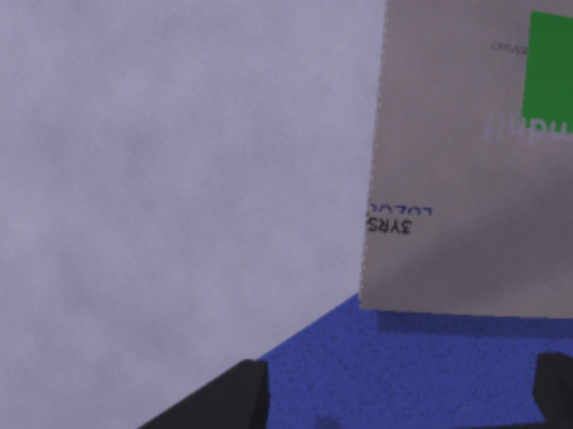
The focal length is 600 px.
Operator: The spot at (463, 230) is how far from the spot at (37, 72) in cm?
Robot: roughly 14.1 centimetres
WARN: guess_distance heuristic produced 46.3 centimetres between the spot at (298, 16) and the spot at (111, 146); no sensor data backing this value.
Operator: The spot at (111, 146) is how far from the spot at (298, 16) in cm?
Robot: roughly 6.9 centimetres
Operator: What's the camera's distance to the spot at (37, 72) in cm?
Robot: roughly 17.7 centimetres
